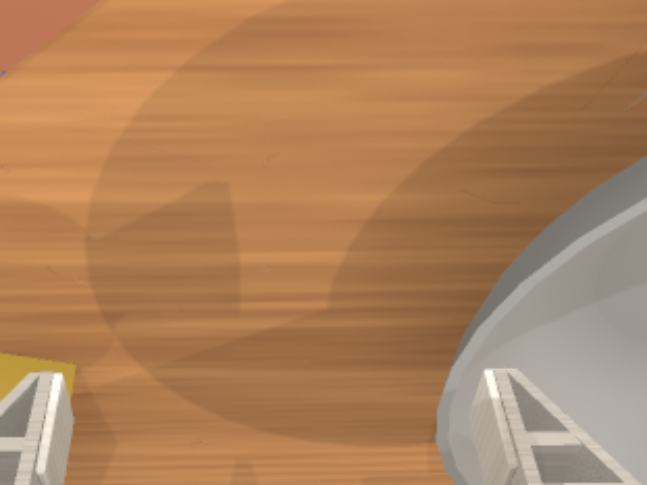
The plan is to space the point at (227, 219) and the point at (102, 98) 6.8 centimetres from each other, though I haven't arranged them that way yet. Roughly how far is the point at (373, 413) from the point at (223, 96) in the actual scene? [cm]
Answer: 13.9 centimetres.
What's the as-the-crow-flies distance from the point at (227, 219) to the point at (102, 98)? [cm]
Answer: 4.7 centimetres.
